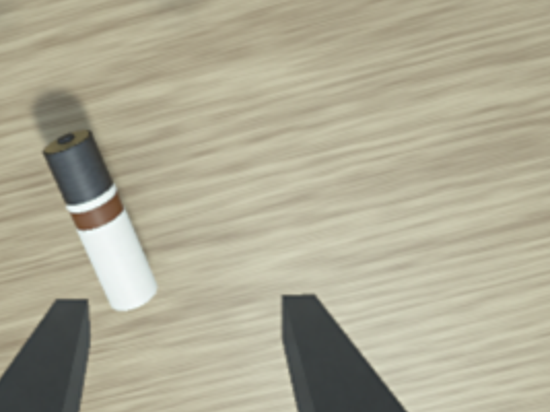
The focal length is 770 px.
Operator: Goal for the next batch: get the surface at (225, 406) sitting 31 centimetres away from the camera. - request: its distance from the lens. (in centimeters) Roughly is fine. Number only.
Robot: 25
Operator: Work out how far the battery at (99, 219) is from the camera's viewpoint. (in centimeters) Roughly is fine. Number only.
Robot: 20
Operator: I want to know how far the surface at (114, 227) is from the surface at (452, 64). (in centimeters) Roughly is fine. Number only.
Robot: 10
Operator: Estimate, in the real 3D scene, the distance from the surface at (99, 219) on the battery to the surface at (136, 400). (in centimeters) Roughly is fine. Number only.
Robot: 7
